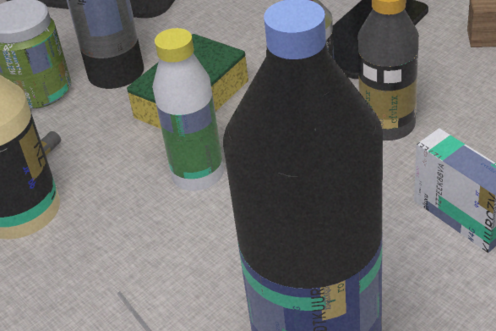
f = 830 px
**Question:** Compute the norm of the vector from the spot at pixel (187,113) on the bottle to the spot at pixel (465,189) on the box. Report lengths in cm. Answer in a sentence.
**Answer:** In the real scene, the spot at pixel (187,113) on the bottle and the spot at pixel (465,189) on the box are separated by 23.8 cm, point to point.

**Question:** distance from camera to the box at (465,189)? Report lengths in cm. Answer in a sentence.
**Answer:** The depth of the box at (465,189) is 66.6 cm.

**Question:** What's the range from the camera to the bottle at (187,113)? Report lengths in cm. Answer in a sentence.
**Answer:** Along the camera's viewing axis, the bottle at (187,113) is 69.4 cm out.

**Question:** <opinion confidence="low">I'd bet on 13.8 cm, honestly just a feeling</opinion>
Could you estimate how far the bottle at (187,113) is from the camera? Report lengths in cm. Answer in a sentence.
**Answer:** The camera sees the bottle at (187,113) at a depth of 69.4 cm.

